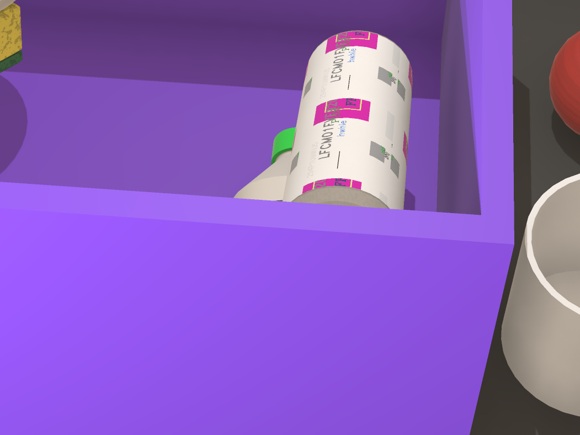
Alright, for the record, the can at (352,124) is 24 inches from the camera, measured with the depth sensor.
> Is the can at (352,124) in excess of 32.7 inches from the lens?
No
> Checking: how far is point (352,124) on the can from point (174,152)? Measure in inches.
About 6.5 inches
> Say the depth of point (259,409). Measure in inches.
About 22.2 inches
